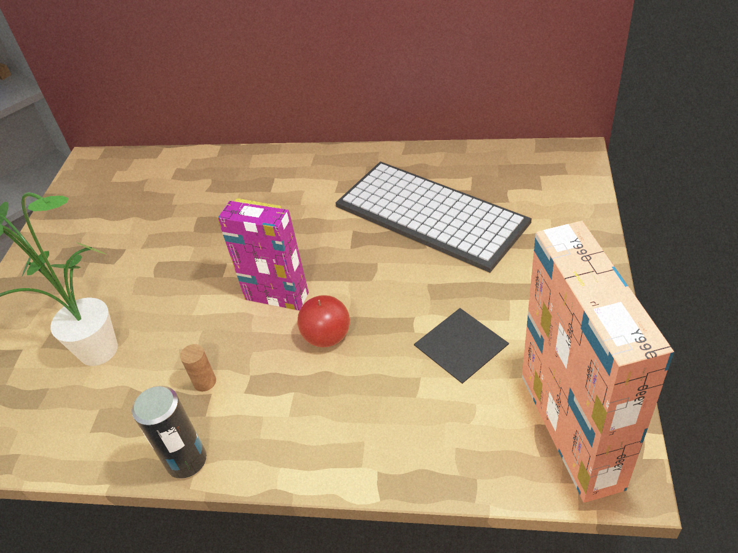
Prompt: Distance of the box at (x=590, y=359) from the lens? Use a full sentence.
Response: The camera depth at the box at (x=590, y=359) is 27.1 inches.

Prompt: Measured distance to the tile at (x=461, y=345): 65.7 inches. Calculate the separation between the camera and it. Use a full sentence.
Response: The camera depth at the tile at (x=461, y=345) is 65.7 inches.

